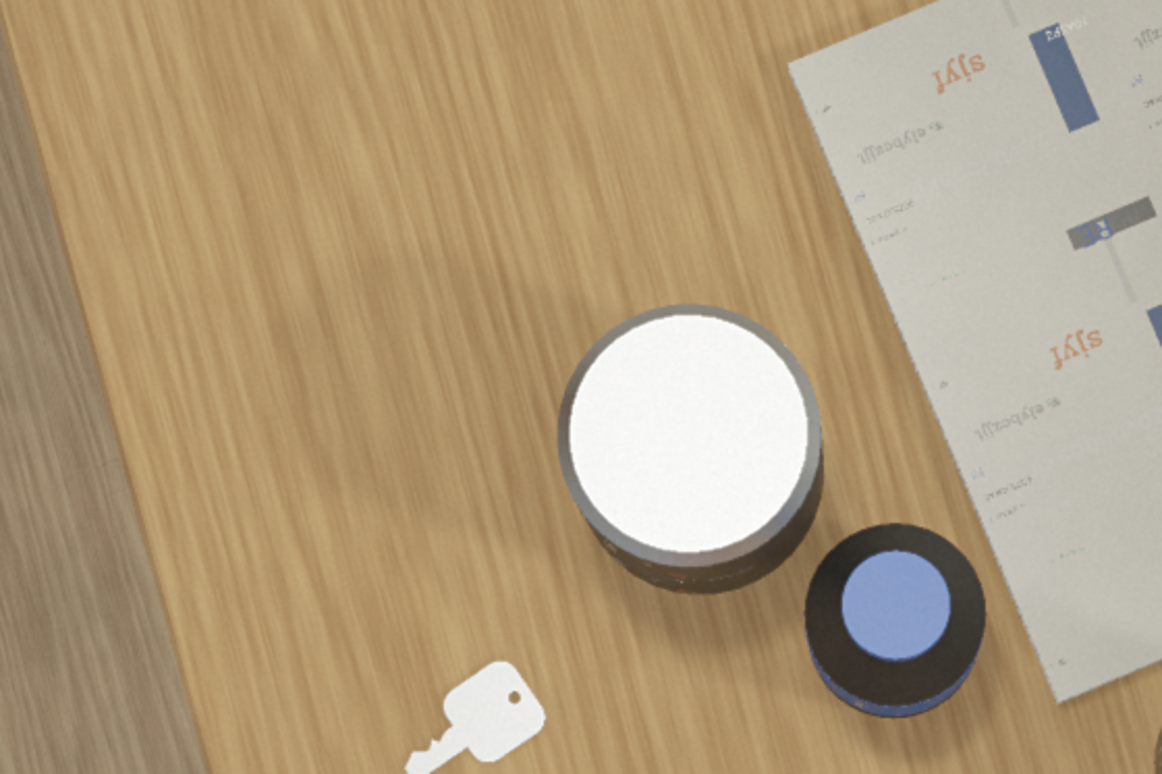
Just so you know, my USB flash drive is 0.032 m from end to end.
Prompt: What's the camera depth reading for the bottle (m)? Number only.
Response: 1.42

